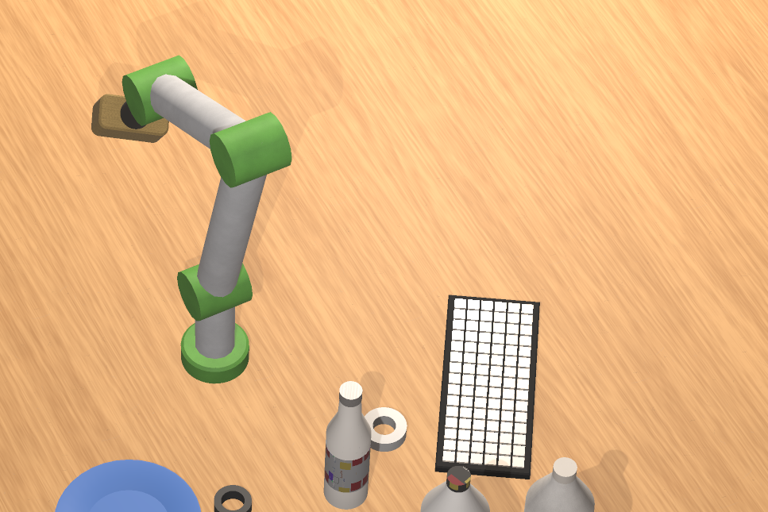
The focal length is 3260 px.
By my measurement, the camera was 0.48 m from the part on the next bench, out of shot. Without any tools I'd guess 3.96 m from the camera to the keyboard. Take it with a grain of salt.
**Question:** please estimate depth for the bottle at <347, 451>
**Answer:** 4.3 m

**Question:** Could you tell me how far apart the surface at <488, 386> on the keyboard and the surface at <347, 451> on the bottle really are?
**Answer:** 0.31 m

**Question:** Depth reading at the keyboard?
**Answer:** 4.52 m

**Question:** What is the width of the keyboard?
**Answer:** 0.13 m

